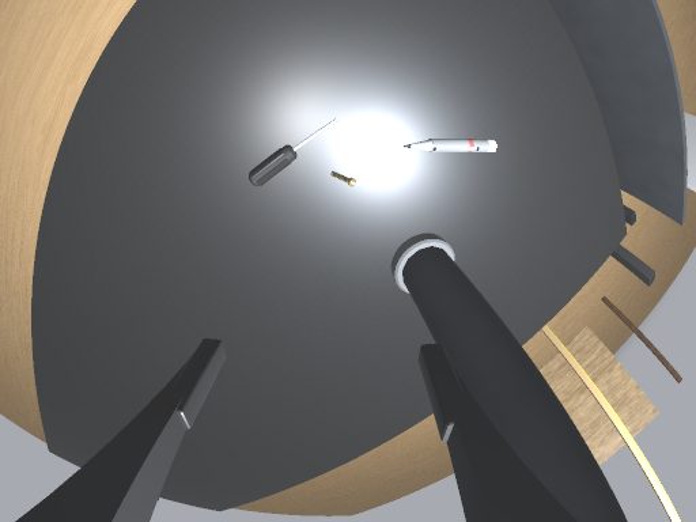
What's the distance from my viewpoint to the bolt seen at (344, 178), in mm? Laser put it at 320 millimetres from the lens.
Depth: 320 millimetres.

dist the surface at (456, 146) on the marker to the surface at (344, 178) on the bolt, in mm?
I get 135 millimetres.

